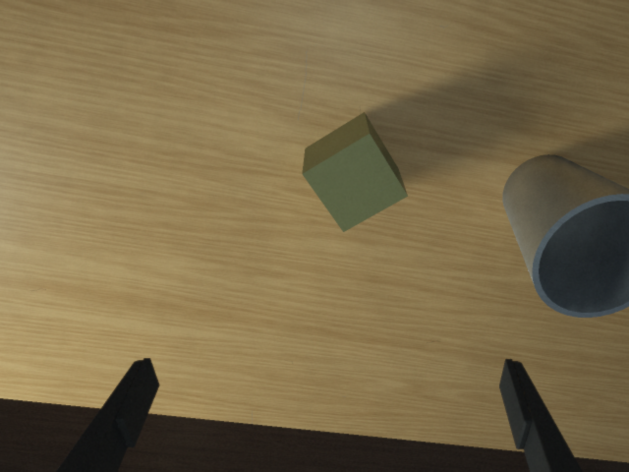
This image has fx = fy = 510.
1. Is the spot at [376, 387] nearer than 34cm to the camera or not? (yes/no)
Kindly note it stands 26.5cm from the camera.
yes
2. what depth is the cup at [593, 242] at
It's 19.2cm away.
